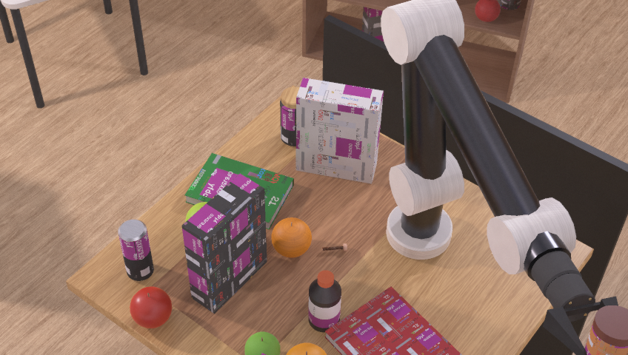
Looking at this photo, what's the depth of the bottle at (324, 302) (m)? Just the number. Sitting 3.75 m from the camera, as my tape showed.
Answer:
3.75
